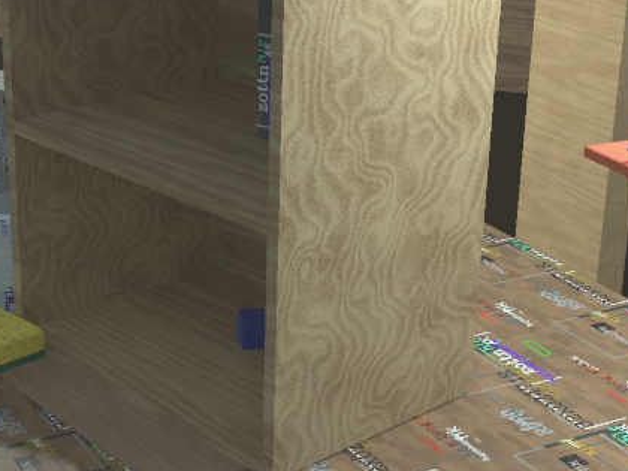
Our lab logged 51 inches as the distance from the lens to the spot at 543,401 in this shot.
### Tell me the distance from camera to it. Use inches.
51 inches

